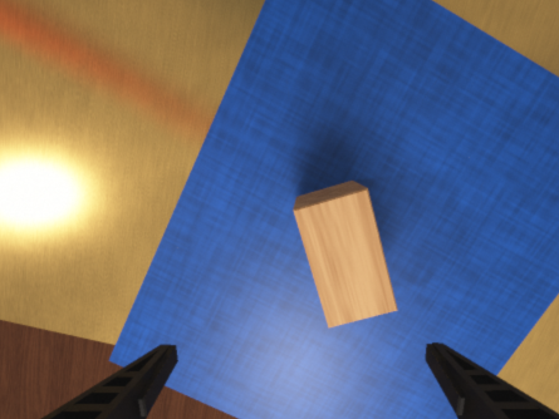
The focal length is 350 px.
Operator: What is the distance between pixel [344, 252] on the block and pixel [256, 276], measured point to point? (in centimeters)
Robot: 12.9 centimetres
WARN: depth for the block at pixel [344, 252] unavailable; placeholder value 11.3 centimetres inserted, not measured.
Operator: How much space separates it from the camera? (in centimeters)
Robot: 25.6 centimetres
